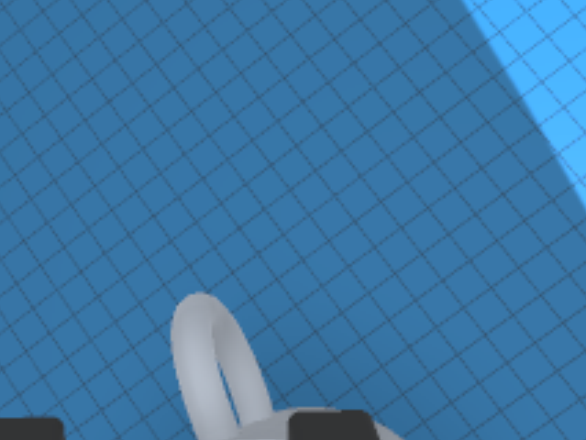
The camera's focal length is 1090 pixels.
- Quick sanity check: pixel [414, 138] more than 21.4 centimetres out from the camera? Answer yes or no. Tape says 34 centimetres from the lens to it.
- yes
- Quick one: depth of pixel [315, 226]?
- 34.1 centimetres
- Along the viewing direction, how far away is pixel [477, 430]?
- 33 centimetres
